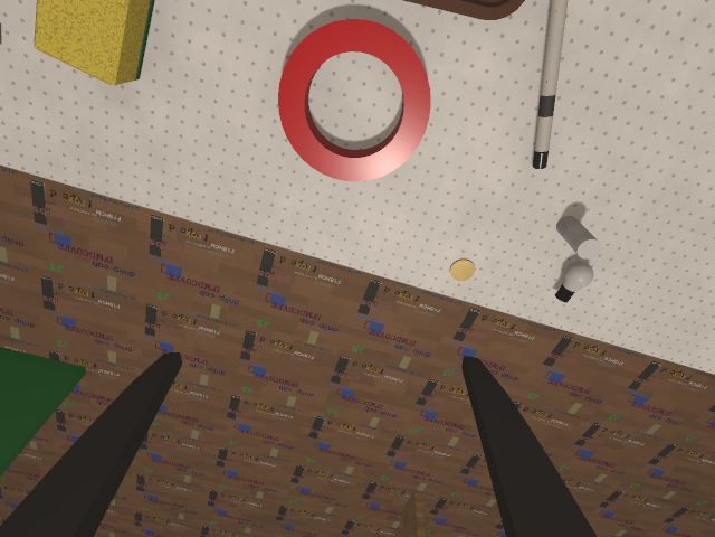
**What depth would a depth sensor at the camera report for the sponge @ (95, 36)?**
about 28.2 cm

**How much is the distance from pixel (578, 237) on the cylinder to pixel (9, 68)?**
about 48.4 cm

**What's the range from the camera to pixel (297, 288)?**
about 131.8 cm

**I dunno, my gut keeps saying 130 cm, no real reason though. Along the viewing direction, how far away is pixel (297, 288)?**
about 131.8 cm

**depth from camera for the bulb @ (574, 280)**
about 38.3 cm

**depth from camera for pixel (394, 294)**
about 131.4 cm

